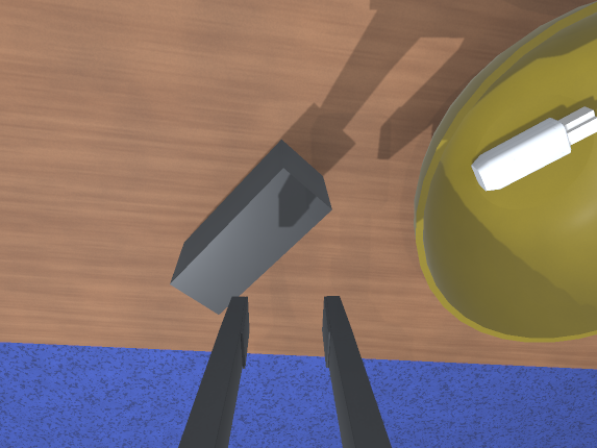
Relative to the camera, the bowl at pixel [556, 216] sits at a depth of 230 mm.
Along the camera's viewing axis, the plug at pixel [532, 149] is 197 mm out.
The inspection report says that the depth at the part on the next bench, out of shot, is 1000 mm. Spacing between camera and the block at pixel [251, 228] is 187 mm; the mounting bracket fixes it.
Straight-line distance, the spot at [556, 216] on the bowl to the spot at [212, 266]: 187 mm.
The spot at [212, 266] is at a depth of 196 mm.
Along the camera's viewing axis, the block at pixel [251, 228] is 187 mm out.
